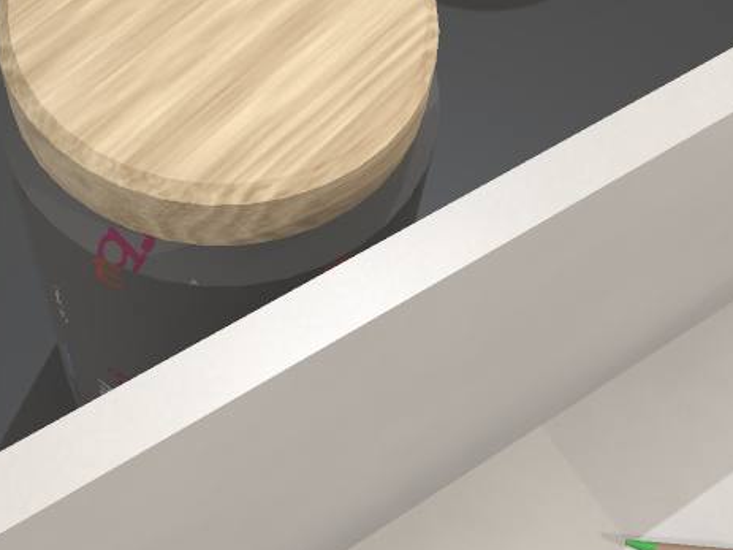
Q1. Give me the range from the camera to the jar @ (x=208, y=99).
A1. 17.3 centimetres

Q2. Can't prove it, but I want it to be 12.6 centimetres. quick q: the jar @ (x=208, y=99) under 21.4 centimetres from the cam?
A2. yes

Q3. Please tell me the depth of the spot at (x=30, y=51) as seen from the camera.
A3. 17.4 centimetres

